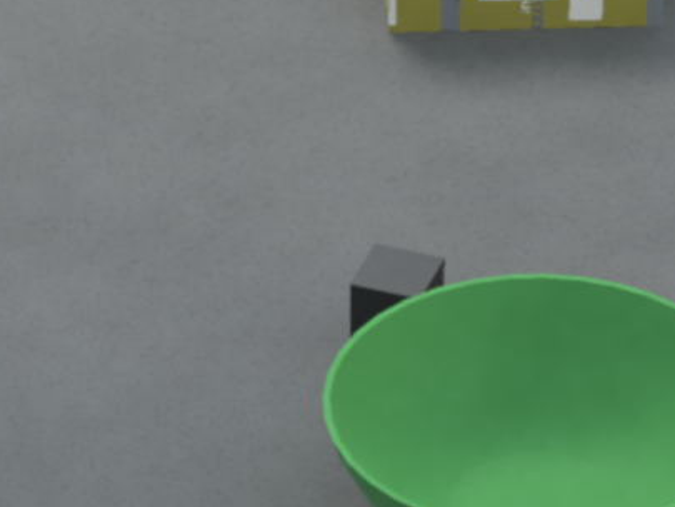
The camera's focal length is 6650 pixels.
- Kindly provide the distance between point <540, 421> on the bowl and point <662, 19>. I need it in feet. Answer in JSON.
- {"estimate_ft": 1.1}
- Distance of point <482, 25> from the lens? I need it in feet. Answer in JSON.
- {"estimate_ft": 10.3}
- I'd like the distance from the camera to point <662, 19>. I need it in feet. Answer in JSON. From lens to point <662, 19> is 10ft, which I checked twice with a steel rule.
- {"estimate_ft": 10}
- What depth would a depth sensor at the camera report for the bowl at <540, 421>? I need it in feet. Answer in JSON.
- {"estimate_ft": 9.2}
